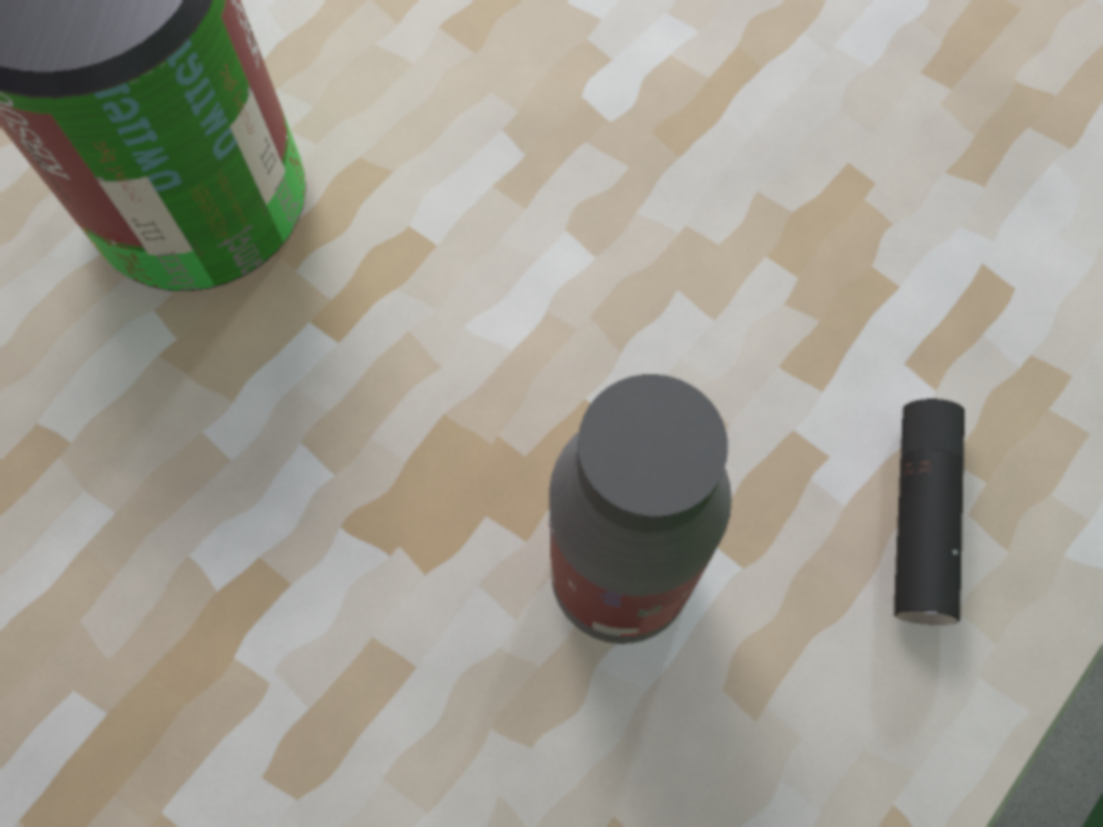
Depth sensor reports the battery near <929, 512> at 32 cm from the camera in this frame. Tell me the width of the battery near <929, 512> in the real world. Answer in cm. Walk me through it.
Distance ≈ 32.0 cm (your figure)
Edge pixels: (899, 510), (962, 512)
Span in the image = √((962 − 899)² + (512 − 510)²) = 63 px
Focal length ≈ 1100 px
Real span = distance × span in the image ÷ focal length = 32.0 × 63 ÷ 1100 = 1.8 cm
